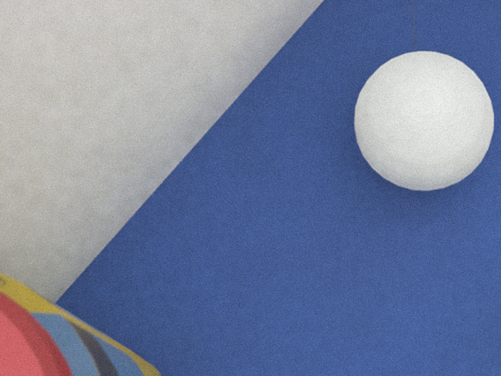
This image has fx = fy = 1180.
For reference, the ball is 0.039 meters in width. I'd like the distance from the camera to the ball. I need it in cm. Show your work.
Real size = 3.9 cm (your figure)
Edges: (354, 121), (493, 121)
Size in the image = 493 - 354 = 139 px
Depth = focal length * real size / size in the image = 1180 * 3.9 / 139 = 33.1 cm
